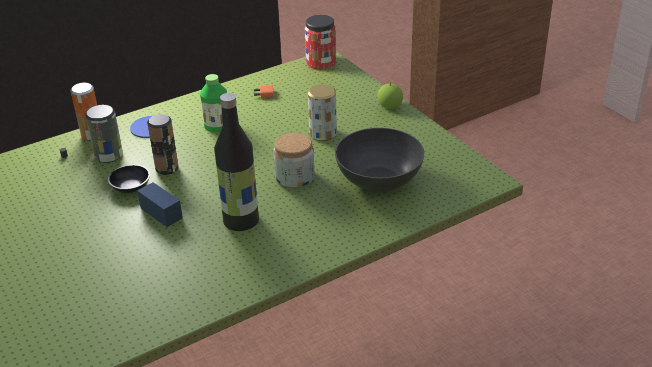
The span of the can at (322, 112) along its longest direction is 13 cm.
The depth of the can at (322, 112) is 200 cm.
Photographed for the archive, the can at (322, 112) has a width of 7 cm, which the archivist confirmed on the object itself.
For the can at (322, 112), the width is 7 cm.
